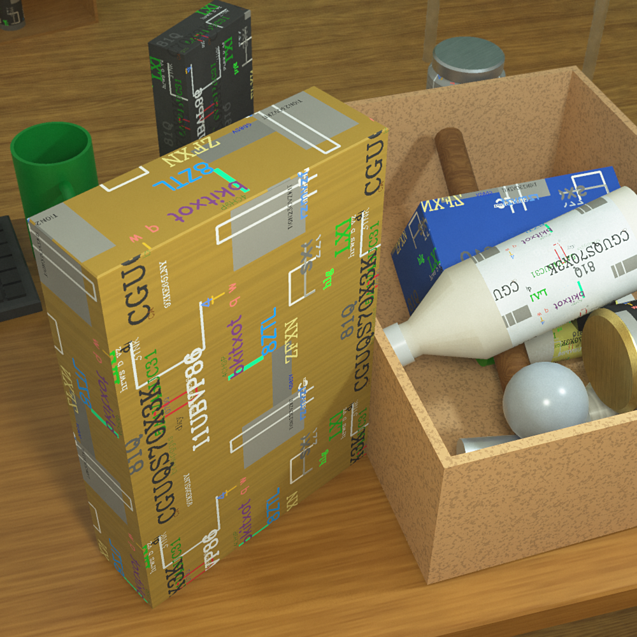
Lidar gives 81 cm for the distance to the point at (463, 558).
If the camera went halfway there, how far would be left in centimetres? 40.5
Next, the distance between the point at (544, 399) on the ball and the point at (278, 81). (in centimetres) 225.7
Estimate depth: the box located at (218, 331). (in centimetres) 67.6
